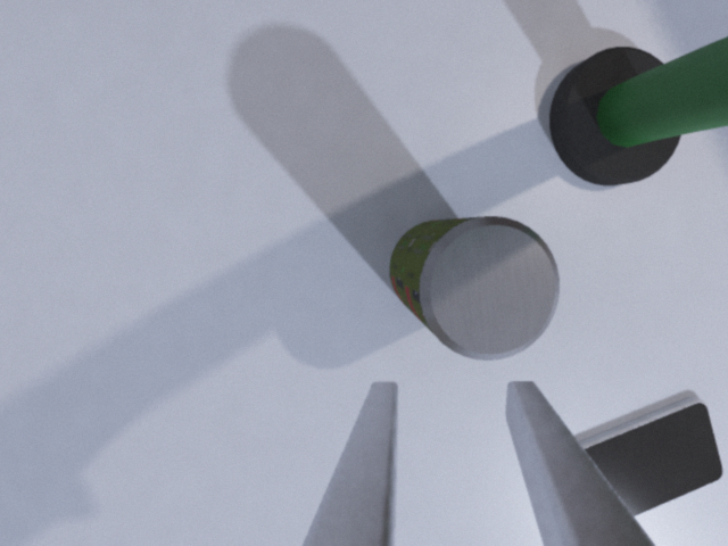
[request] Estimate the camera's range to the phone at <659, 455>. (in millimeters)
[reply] 358
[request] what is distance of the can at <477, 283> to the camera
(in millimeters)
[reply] 220
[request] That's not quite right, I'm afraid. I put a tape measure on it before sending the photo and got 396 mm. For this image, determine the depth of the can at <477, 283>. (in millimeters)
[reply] 396
